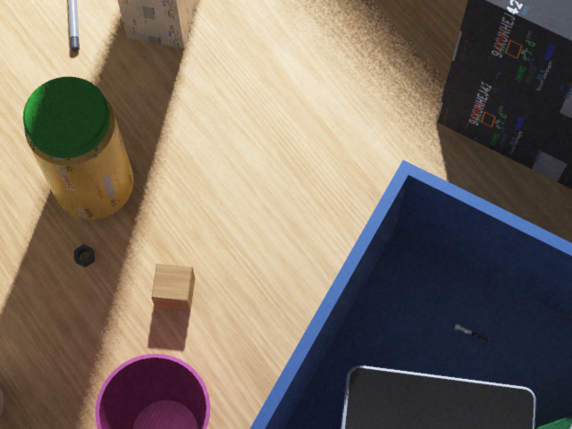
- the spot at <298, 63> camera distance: 41.1 inches
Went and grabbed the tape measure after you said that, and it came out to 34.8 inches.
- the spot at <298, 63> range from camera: 34.8 inches
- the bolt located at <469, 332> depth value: 31.3 inches
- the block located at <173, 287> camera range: 31.1 inches
